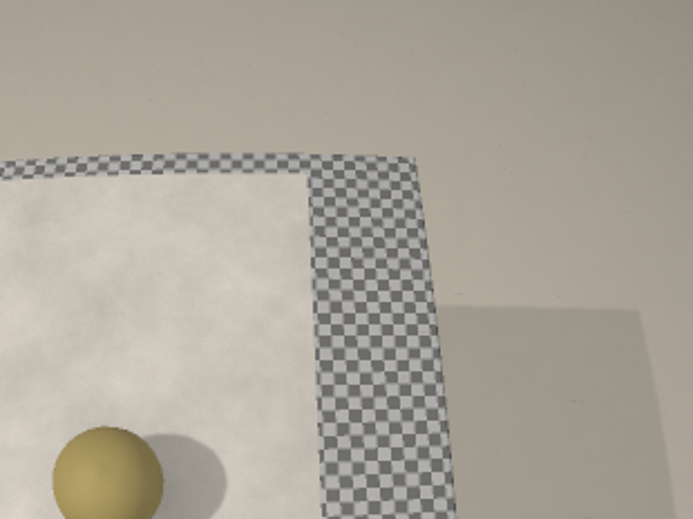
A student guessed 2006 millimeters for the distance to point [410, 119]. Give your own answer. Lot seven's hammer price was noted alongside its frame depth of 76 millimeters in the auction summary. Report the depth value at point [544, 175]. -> 1699 millimeters.
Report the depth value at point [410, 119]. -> 1722 millimeters.
